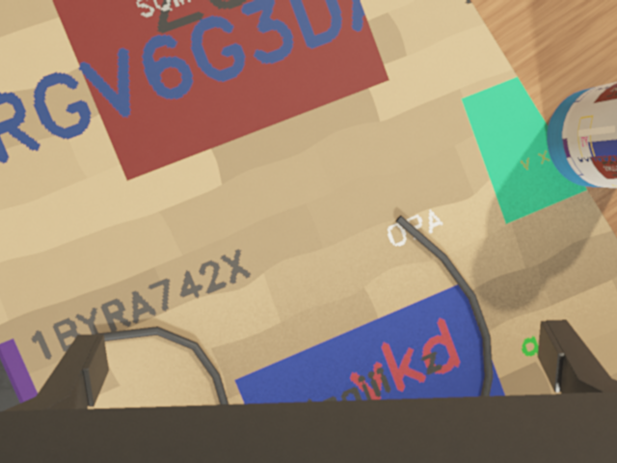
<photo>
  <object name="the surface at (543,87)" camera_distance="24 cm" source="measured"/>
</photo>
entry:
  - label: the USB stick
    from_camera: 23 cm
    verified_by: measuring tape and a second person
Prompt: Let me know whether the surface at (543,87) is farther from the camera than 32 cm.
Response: no

